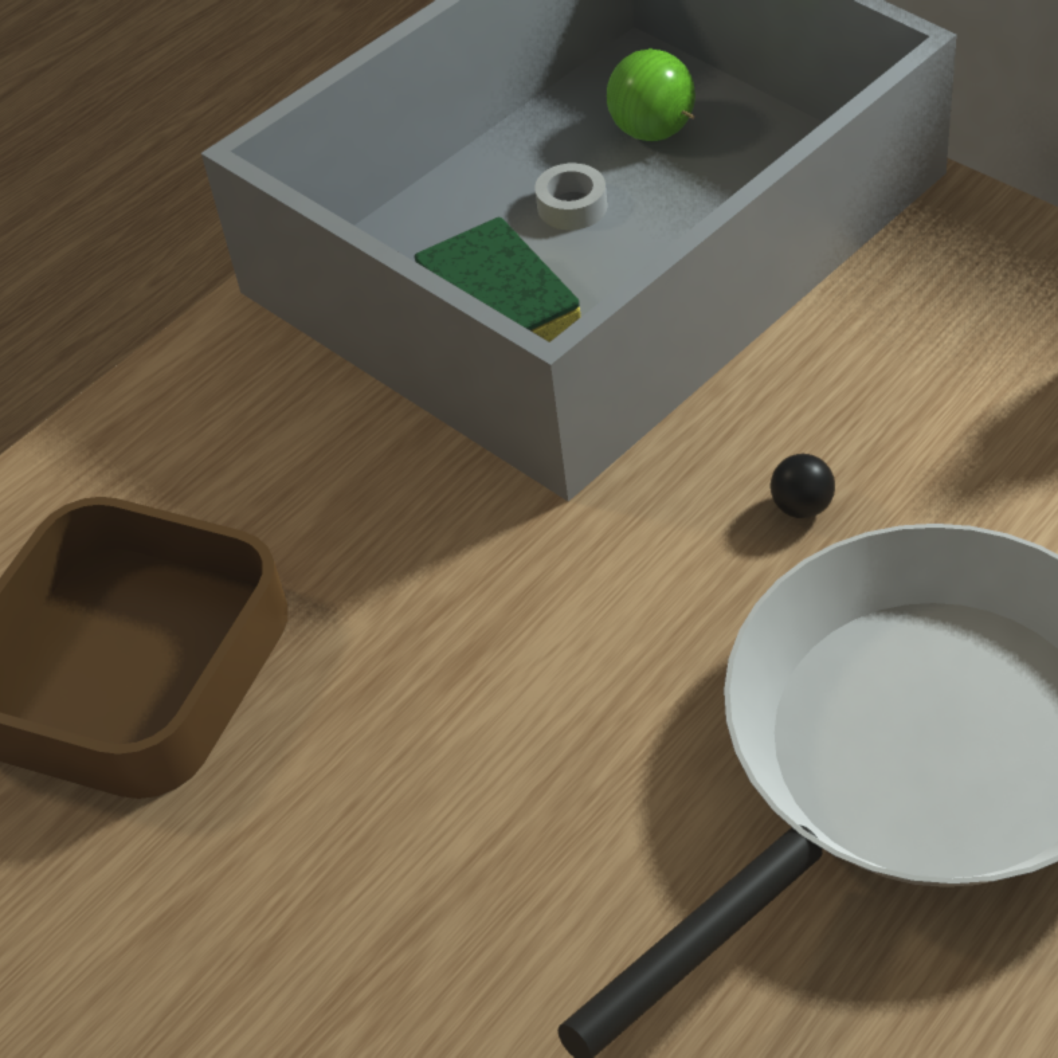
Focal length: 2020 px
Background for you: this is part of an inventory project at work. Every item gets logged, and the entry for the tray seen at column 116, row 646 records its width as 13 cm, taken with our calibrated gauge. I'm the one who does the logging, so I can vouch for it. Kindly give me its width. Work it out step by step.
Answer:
True size = 13.0 cm (your figure)
So the width is 13.0 cm.
